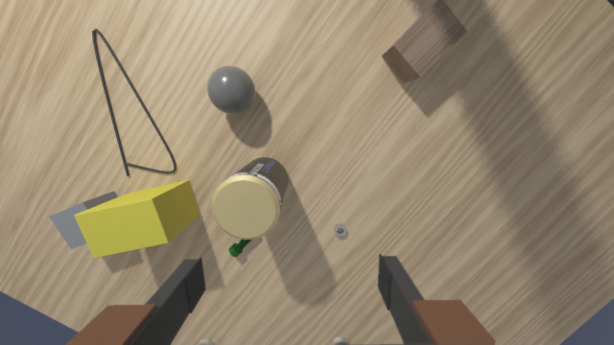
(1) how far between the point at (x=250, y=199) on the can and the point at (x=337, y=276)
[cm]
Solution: 23.4
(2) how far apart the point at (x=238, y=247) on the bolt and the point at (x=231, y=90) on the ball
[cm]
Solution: 22.2
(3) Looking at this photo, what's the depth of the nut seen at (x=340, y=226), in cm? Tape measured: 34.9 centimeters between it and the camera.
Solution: 34.9
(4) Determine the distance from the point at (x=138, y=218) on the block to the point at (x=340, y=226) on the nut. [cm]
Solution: 25.5
